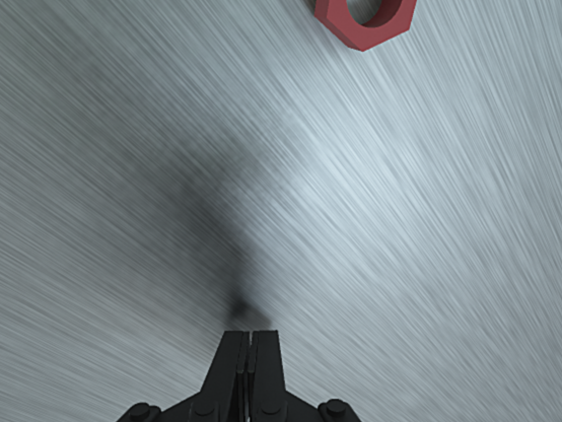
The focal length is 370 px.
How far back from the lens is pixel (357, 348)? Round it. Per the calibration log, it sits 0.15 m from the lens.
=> 0.15 m
